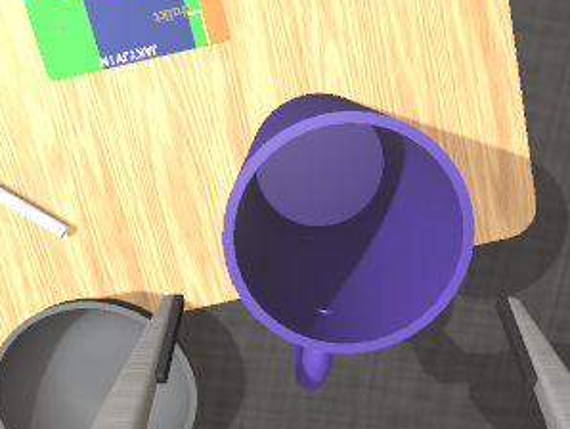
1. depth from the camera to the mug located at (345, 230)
22.8 centimeters
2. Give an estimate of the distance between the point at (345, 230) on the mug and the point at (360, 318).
8 centimeters
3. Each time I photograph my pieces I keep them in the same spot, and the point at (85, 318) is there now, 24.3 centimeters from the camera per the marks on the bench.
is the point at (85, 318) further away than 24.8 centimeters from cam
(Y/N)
N
